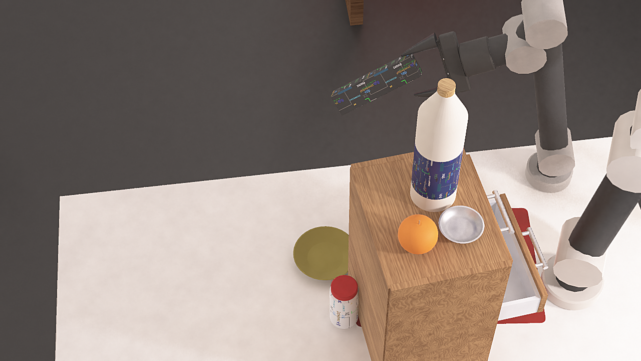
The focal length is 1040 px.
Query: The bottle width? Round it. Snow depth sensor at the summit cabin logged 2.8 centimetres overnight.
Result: about 9 centimetres
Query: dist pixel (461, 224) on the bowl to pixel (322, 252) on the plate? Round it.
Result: about 54 centimetres
